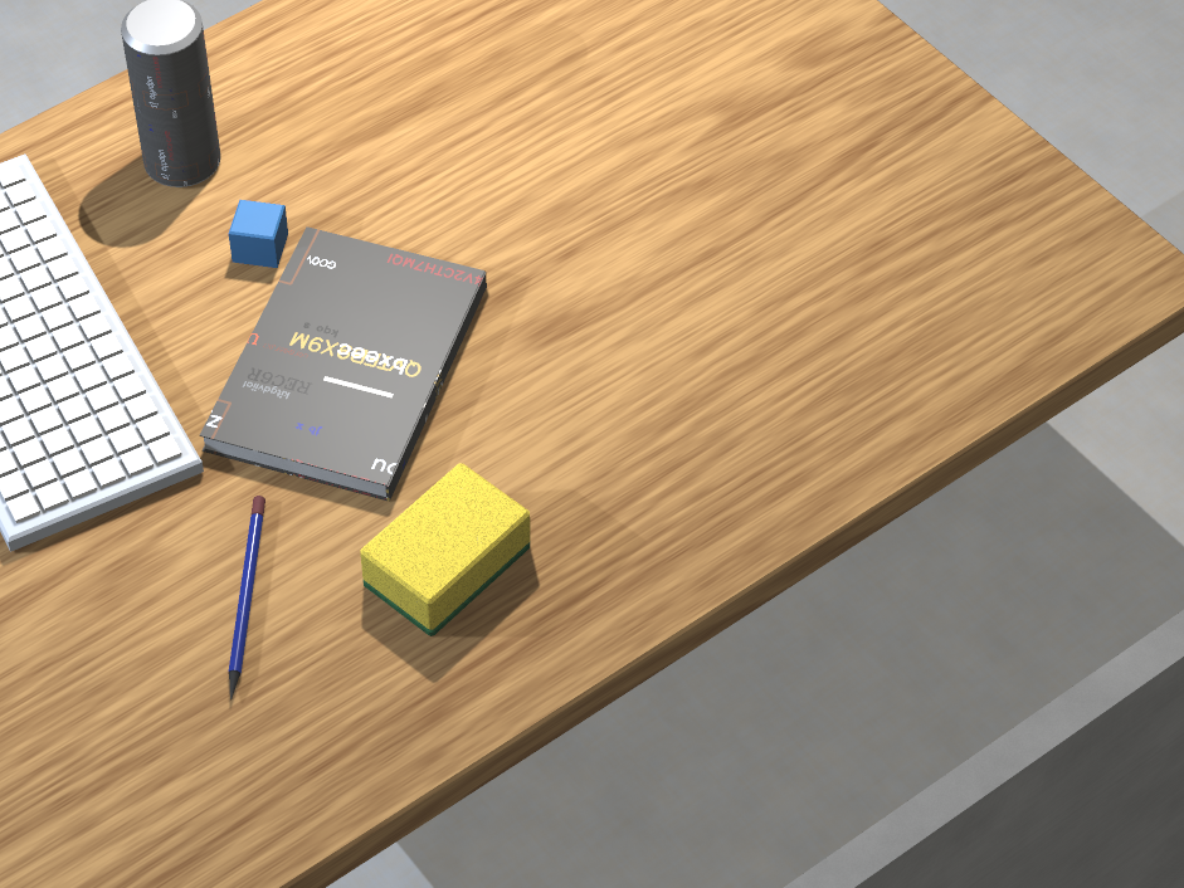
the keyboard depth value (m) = 1.8
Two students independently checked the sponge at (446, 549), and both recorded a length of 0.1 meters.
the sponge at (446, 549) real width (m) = 0.07
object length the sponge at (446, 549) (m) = 0.1
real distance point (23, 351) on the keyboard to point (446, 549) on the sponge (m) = 0.34
